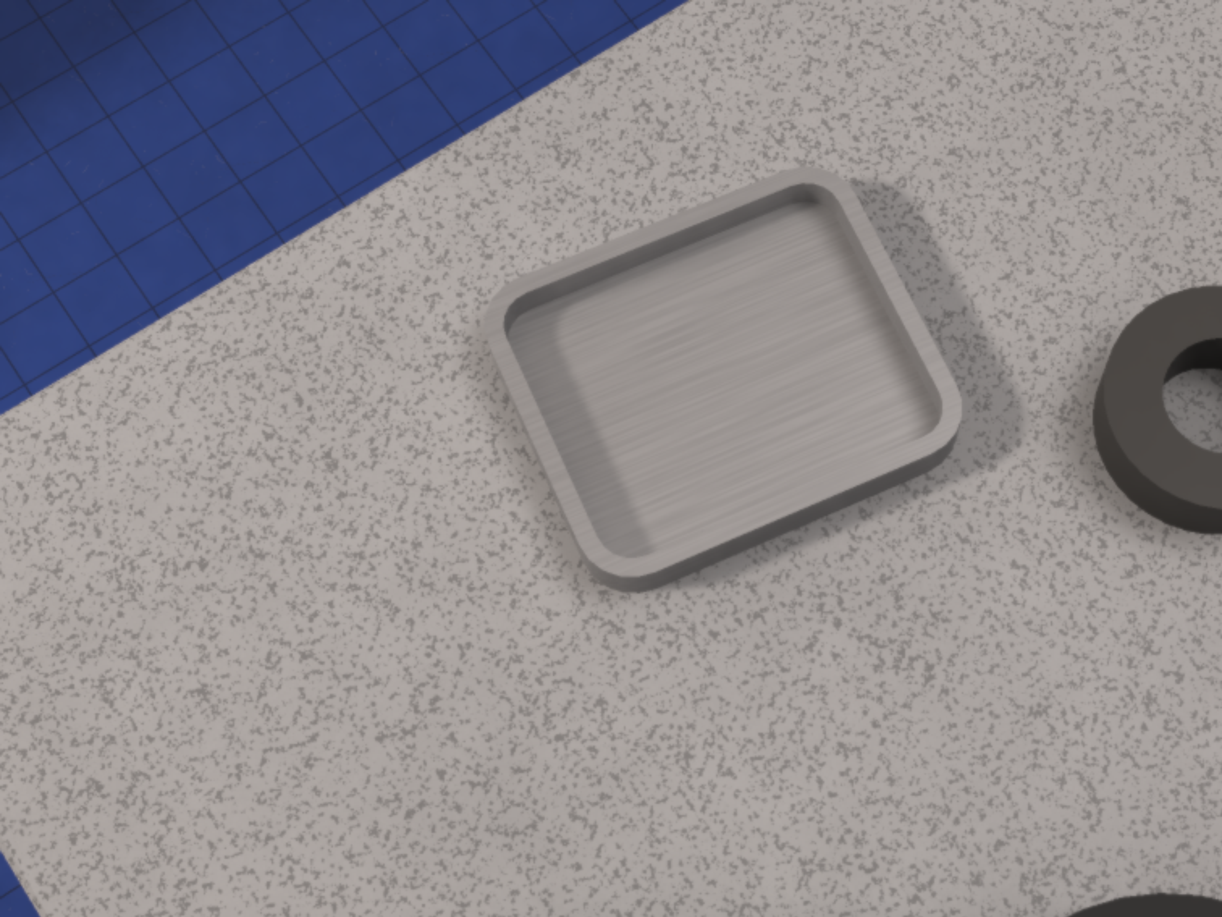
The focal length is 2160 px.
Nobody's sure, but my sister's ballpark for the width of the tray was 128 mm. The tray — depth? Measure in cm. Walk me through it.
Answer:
Physical size: about 10.6 cm
Endpoints: (536, 455), (907, 295)
Apparent size = sqrt((907 - 536)^2 + (455 - 295)^2) = 404 px
Depth = focal length * physical size / apparent size = 2160 * 10.6 / 404 = 56.7 cm
